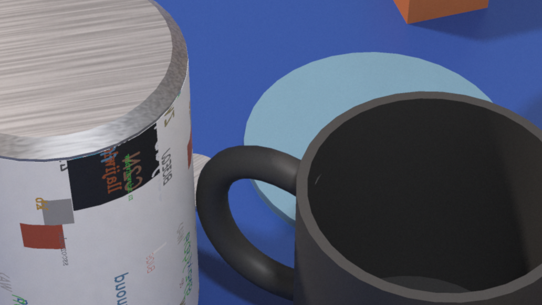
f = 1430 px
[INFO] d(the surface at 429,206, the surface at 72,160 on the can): 0.128 m.
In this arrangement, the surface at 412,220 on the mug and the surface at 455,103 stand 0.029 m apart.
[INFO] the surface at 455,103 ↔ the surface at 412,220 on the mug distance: 0.029 m.
